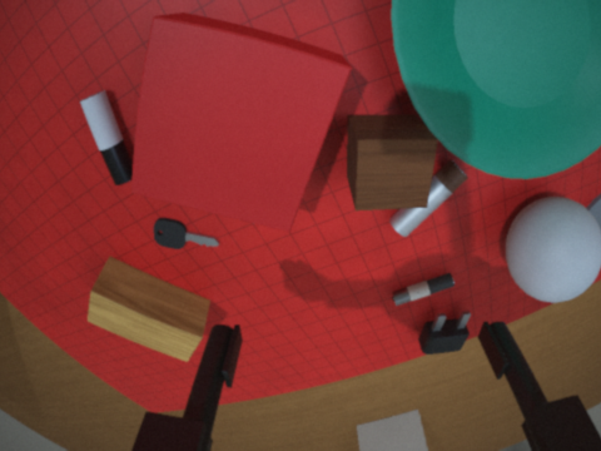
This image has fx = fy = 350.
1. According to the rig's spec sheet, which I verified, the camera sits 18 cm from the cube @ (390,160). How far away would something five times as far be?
That comes to 90 cm.
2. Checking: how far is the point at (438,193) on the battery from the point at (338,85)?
11.3 cm
